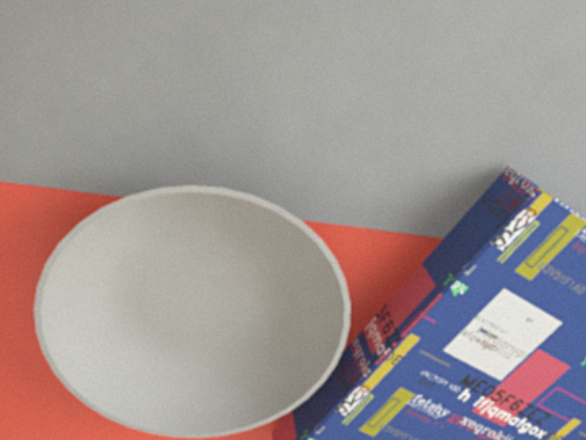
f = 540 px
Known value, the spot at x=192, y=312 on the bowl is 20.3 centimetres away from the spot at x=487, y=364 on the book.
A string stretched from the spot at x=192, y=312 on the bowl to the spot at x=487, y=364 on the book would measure 20.3 centimetres.
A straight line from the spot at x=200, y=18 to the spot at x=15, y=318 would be 23.7 centimetres long.
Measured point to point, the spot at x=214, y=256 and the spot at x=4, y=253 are 13.5 centimetres apart.
